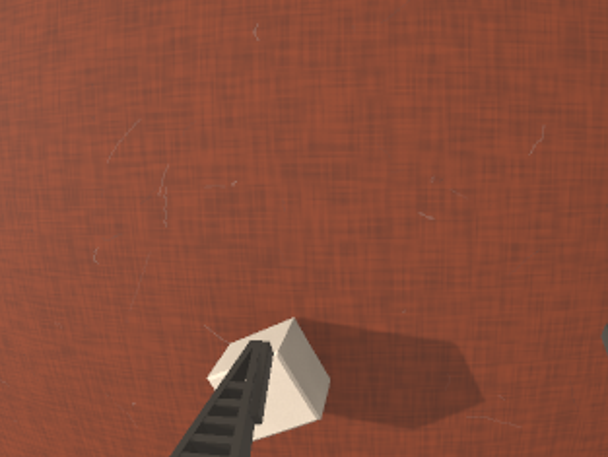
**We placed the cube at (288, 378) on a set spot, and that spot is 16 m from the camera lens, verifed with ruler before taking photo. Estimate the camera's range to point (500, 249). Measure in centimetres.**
16.6 centimetres

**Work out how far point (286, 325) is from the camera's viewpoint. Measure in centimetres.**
18 centimetres

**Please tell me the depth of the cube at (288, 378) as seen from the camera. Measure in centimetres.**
I think there's been a mix-up: it looks like 16 centimetres, not 16 m.

